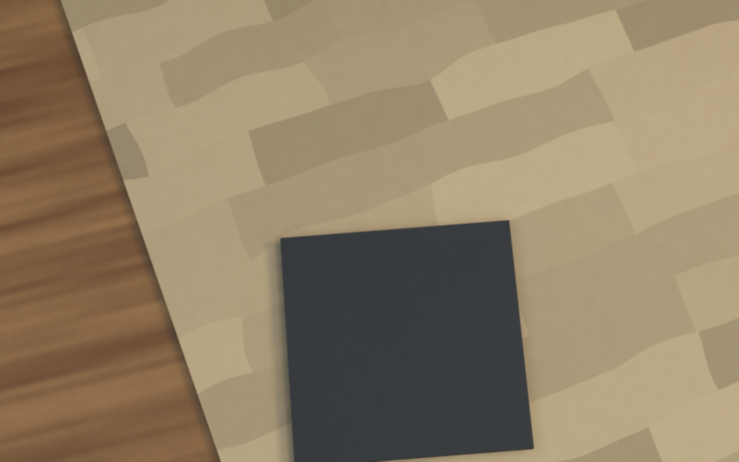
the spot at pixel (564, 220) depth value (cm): 43.5
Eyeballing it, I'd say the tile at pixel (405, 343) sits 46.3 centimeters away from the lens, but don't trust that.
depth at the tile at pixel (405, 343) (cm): 42.3
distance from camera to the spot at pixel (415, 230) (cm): 43.2
